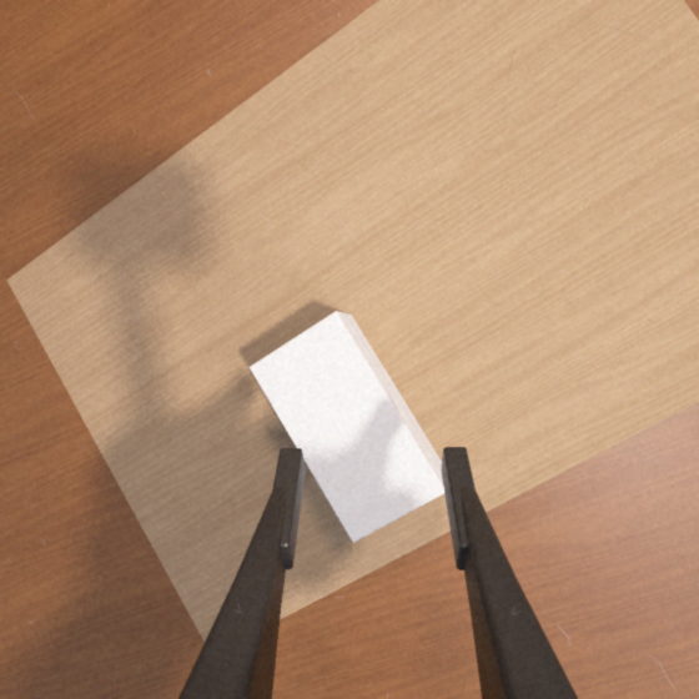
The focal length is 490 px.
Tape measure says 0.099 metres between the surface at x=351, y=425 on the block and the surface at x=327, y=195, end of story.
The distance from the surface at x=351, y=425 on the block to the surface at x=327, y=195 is 0.099 metres.
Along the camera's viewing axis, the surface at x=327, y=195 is 0.21 metres out.
